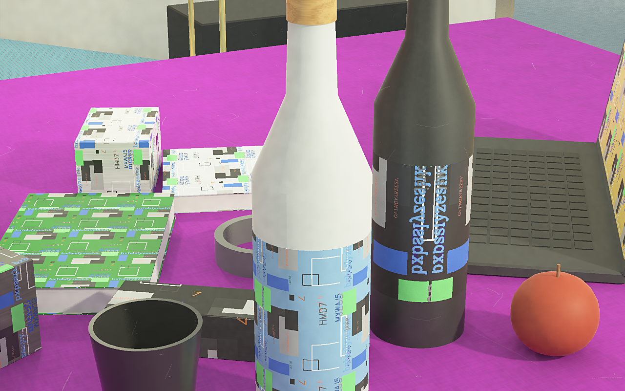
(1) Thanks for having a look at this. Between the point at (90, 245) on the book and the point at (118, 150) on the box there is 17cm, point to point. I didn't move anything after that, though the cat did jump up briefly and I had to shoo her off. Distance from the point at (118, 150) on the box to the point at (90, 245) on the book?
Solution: 17cm
